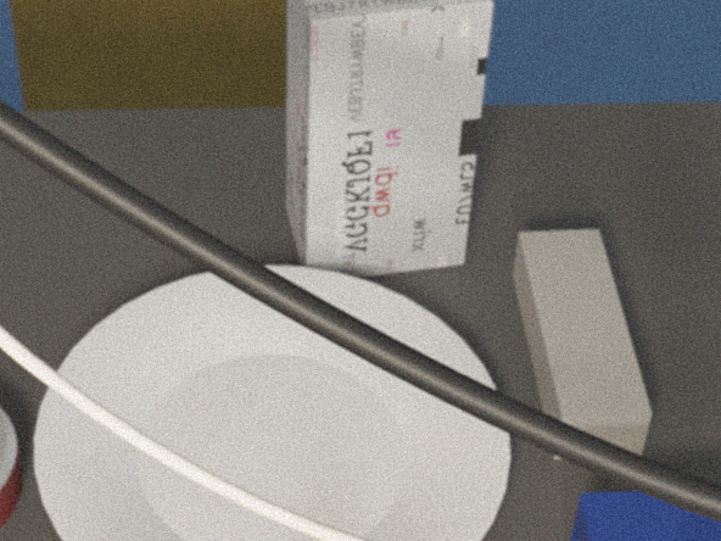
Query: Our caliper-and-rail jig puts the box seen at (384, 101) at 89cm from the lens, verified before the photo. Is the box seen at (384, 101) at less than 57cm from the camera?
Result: No
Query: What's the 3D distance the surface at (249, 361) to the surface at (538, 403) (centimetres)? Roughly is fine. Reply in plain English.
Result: The 3D distance between the surface at (249, 361) and the surface at (538, 403) comes to 17cm.
